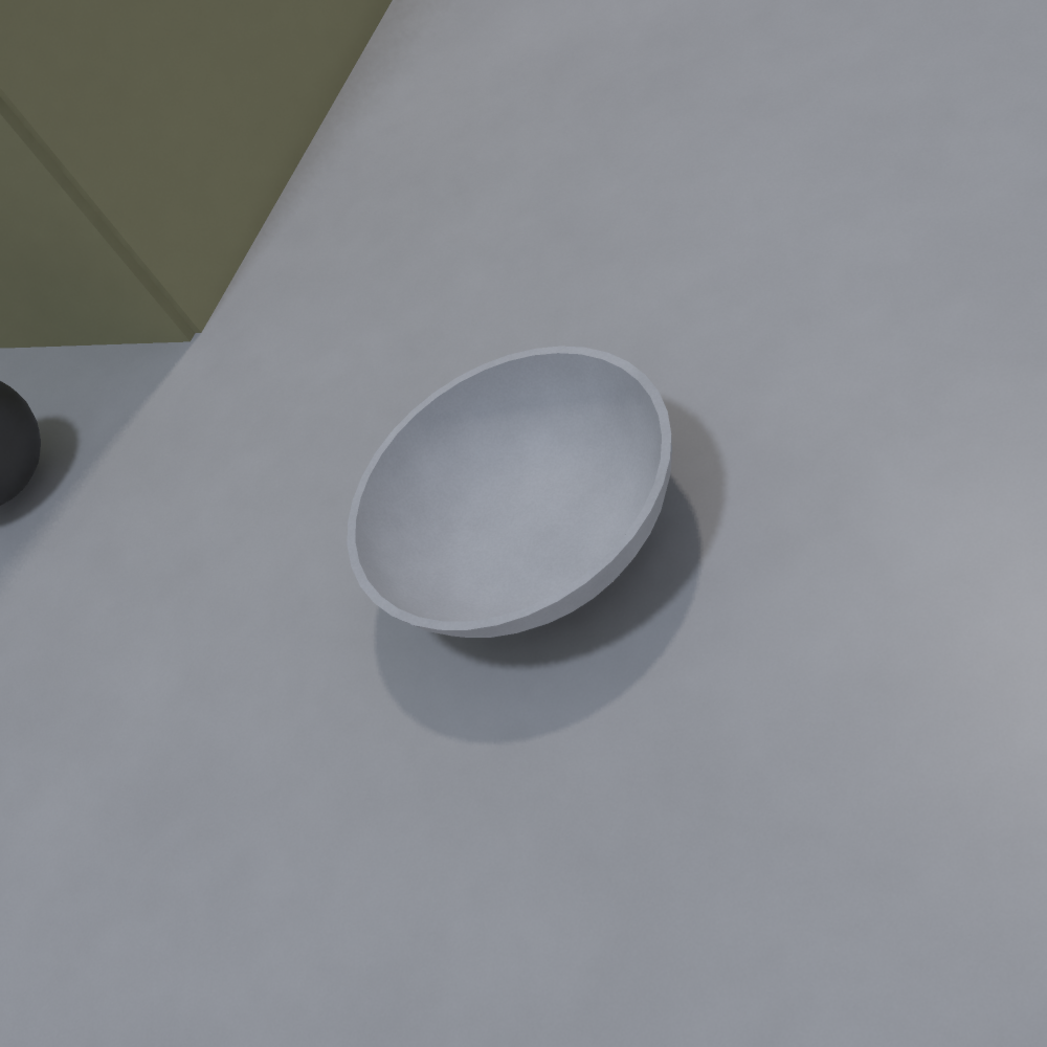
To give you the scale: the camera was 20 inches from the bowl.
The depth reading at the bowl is 20 inches.
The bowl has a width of 4.2 inches.
